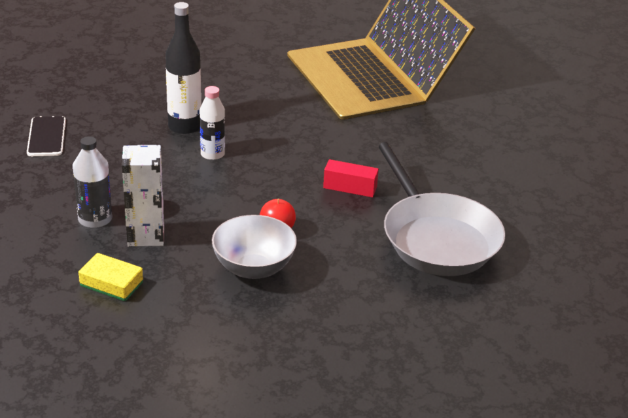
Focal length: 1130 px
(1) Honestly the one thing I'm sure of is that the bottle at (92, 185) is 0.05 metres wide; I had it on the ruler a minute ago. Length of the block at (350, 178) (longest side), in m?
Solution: 0.09 metres
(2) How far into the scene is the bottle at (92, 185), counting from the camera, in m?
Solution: 1.68 metres
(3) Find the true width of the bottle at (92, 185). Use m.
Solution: 0.05 metres
